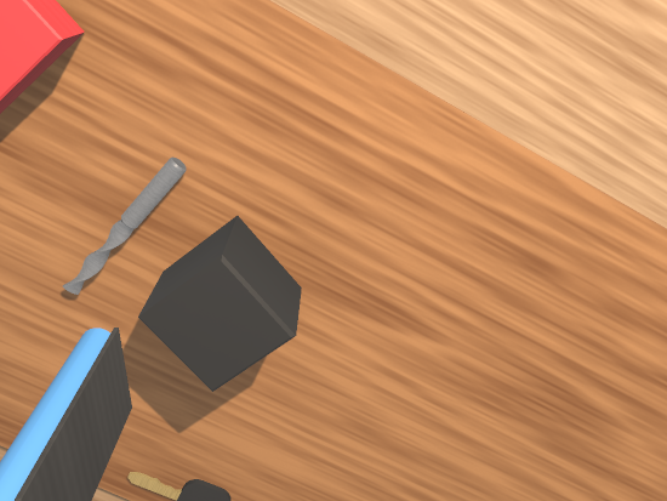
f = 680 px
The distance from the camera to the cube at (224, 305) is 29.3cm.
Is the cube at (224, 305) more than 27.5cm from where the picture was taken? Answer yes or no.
Yes
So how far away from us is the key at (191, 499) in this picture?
Approx. 39.8cm
